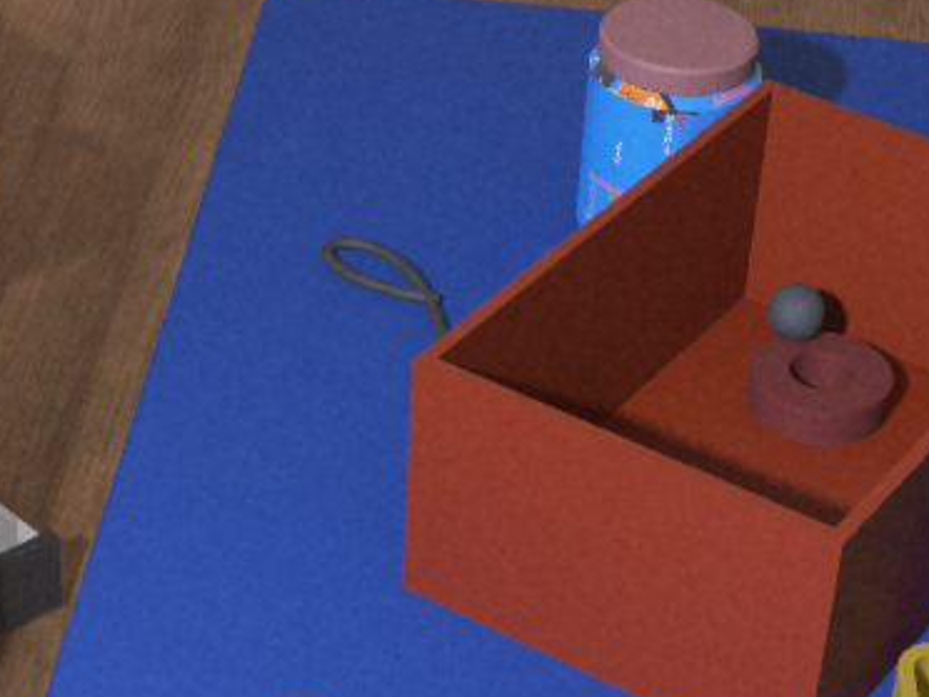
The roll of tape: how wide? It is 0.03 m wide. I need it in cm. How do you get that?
True span = 3.0 cm (as stated)
There's nothing to calculate: the width is 3.0 cm.
